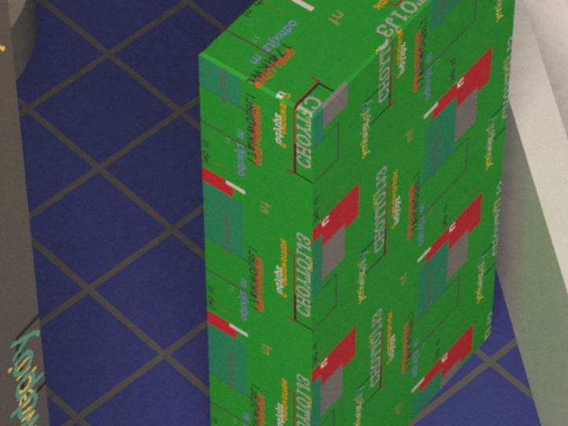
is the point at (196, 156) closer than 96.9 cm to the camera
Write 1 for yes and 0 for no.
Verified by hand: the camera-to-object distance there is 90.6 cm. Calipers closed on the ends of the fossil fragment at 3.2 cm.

1

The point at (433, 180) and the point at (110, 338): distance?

about 12.5 cm

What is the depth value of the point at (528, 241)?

about 82.8 cm

